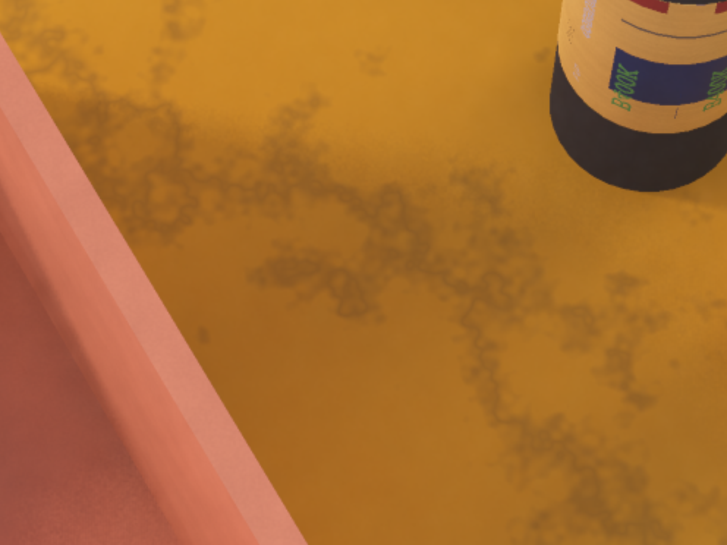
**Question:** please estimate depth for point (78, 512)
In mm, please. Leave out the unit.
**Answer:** 692

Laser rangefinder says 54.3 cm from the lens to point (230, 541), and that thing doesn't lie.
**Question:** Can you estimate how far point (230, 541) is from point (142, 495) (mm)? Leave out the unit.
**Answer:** 130

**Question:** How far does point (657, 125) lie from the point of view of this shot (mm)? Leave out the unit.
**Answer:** 669

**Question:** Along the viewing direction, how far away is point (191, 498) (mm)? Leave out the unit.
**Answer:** 577

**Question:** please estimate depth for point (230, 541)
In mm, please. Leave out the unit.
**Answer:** 543

